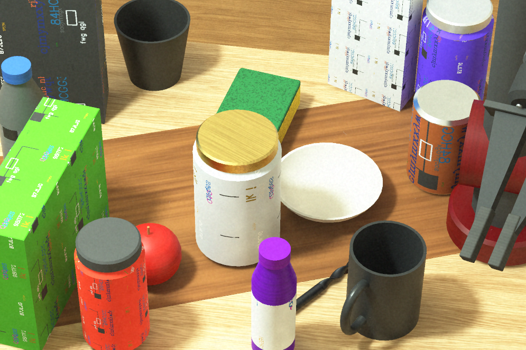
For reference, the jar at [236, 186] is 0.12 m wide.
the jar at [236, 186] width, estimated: 0.12 m
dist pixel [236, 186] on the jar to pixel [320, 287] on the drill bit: 0.2 m
